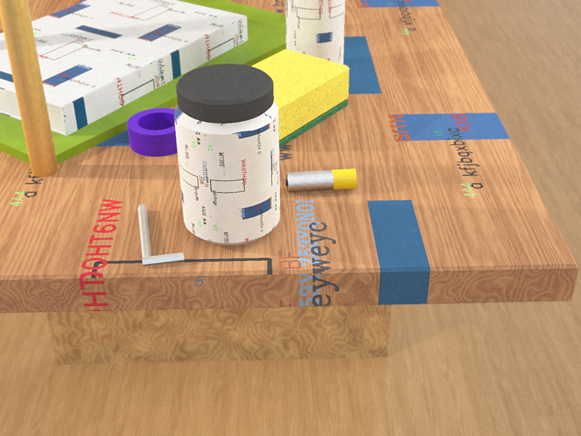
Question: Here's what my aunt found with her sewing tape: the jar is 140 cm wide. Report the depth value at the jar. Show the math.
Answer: 140 cm can't be right, so I'll go by the picture.
Actual span ~ 6.3 cm
Opposite edges: (178, 155), (279, 153)
Span in pixels = sqrt((279 - 178)**2 + (155 - 153)**2) = 101 px
Focal length ~ 830 px
Distance = focal length * actual span / span in pixels = 830 * 6.3 / 101 = 51.8 cm
